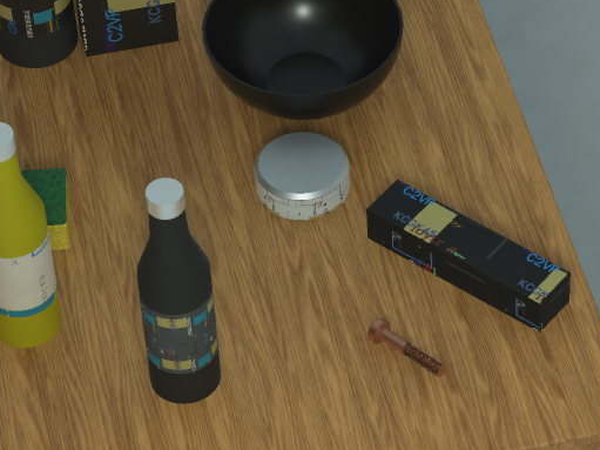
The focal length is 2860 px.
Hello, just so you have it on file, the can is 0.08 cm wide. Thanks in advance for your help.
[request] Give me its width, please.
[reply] I think there's been a mix-up: it looks like 0.08 m, not 0.08 cm.
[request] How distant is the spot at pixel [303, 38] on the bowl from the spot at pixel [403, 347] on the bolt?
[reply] 0.4 m
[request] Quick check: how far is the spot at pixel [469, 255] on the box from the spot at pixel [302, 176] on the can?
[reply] 0.18 m
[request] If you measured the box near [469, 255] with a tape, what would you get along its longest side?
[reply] 0.2 m
